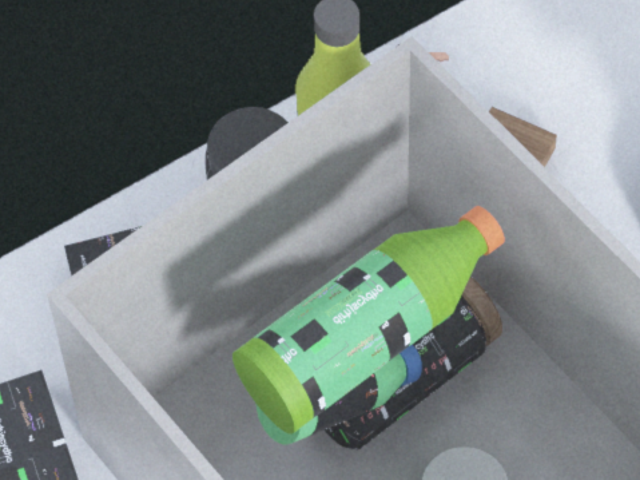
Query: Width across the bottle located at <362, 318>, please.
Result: approximately 0.06 m
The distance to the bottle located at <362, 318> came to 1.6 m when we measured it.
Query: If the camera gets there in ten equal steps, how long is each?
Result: 0.16 m
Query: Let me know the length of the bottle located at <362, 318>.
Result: approximately 0.2 m
